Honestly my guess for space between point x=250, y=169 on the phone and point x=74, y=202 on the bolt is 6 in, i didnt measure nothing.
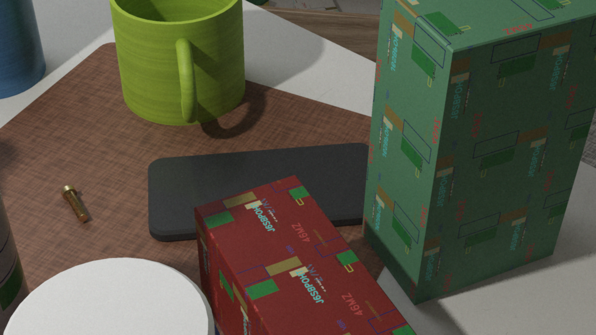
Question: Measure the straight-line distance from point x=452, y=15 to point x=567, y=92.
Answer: 3 in

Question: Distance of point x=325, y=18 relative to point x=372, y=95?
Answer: 31.5 in

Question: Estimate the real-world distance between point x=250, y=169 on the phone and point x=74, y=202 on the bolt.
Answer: 4.5 in

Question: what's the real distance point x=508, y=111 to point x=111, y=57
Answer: 14.3 in

